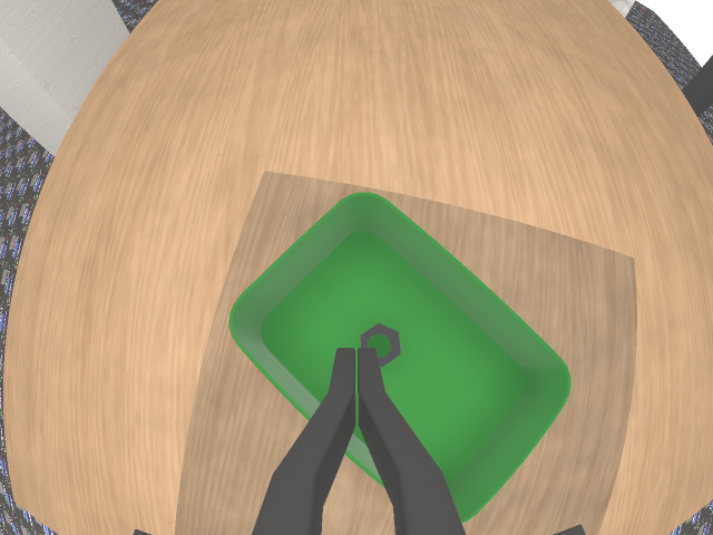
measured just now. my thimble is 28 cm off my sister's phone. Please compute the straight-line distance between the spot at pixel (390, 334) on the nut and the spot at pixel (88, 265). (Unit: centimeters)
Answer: 29.6 cm
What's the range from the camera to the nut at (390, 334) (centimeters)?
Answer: 20.9 cm
